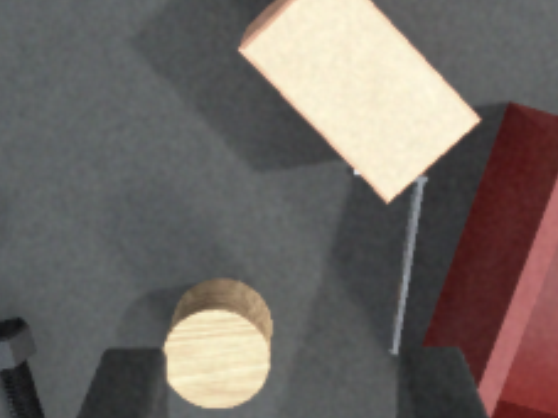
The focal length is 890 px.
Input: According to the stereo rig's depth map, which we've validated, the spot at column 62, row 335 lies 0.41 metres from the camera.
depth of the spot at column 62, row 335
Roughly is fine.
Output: 0.41 metres.
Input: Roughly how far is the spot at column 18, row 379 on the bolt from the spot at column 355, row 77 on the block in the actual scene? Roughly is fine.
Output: ~0.21 metres.
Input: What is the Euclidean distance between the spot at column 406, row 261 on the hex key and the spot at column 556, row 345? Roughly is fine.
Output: ~0.08 metres.
